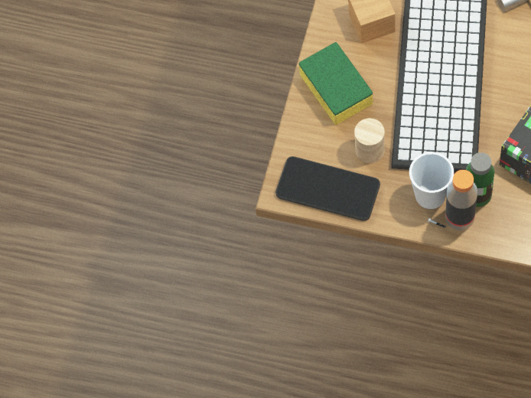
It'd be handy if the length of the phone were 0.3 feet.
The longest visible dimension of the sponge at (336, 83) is 0.4 feet.
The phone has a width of 0.2 feet.
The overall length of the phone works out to 0.5 feet.
